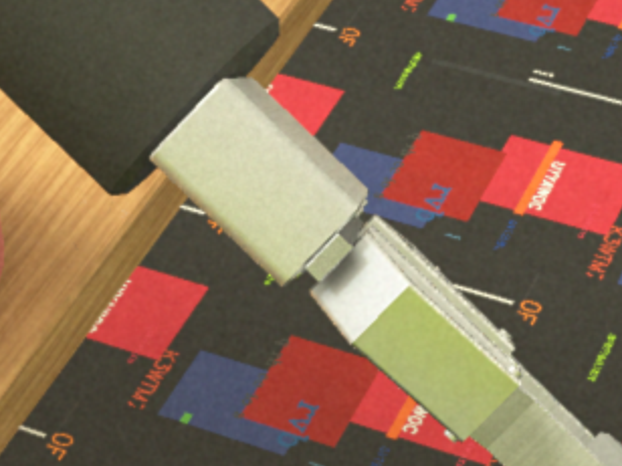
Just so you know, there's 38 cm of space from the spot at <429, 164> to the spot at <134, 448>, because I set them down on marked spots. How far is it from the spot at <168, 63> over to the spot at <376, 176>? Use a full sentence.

In the real scene, the spot at <168, 63> and the spot at <376, 176> are separated by 126.1 cm, point to point.

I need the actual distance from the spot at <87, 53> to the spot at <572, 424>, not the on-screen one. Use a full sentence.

As the crow flies, the spot at <87, 53> to the spot at <572, 424> is 15.7 cm.

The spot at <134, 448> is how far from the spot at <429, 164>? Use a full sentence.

Going straight from the spot at <429, 164> to the spot at <134, 448> covers 38 cm.

